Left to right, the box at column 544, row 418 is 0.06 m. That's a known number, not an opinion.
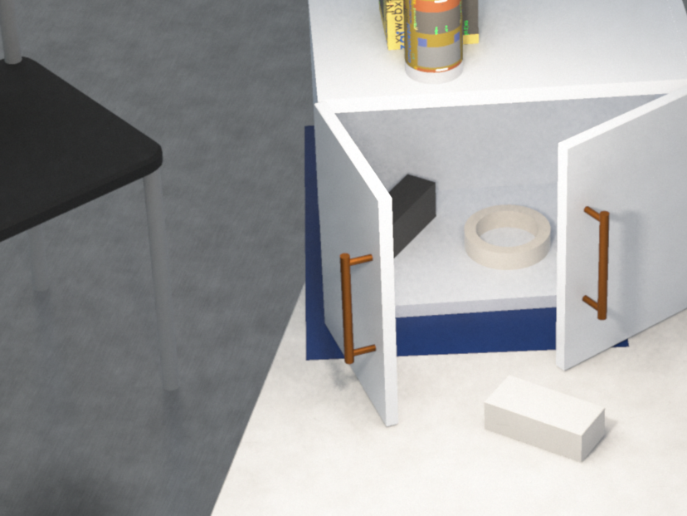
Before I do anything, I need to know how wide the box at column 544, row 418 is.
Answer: It's 0.06 m, as stated.
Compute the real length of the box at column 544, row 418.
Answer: It's 0.12 m long.
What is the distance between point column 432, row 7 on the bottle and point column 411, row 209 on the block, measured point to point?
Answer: I get 0.33 m.
